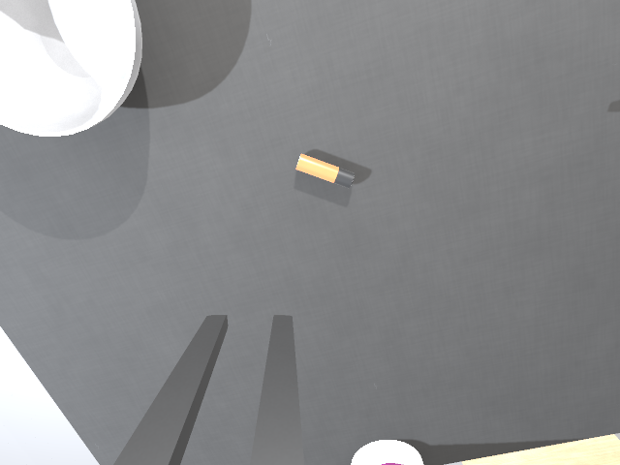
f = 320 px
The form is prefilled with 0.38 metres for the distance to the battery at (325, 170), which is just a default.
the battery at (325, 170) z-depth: 0.277 metres
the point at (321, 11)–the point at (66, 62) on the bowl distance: 0.211 metres
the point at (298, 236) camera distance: 0.313 metres
